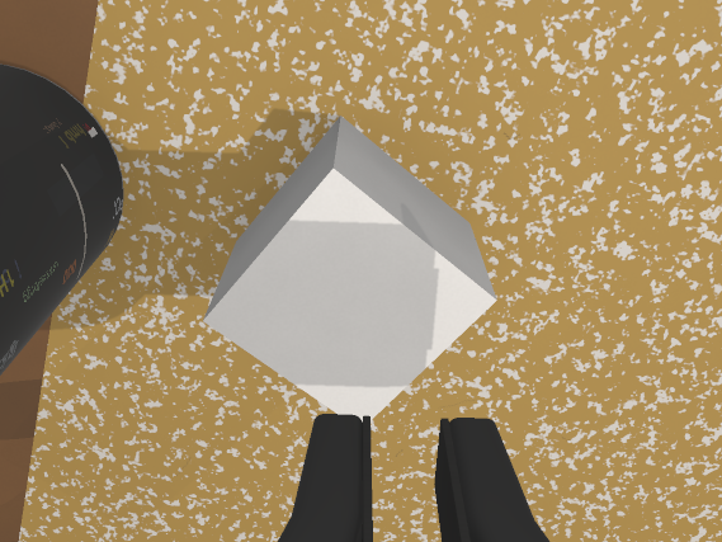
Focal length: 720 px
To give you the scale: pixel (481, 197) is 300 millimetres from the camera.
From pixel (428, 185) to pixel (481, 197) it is 23 millimetres.
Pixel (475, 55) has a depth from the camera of 276 millimetres.
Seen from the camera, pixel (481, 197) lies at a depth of 300 millimetres.
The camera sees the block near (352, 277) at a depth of 238 millimetres.
